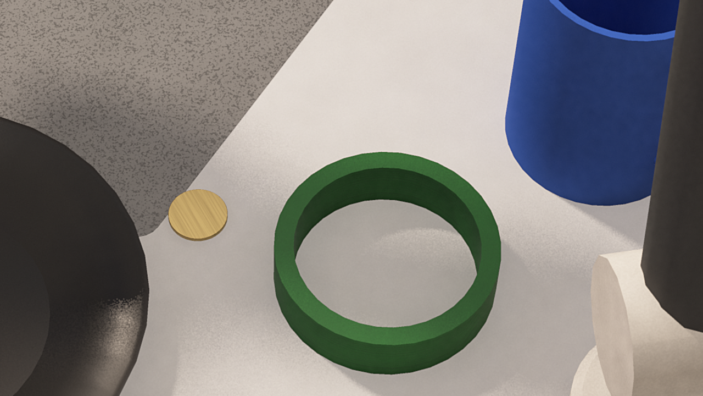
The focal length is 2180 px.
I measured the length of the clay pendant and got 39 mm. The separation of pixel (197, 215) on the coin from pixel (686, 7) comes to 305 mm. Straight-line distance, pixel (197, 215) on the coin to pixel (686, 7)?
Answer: It's 305 mm.
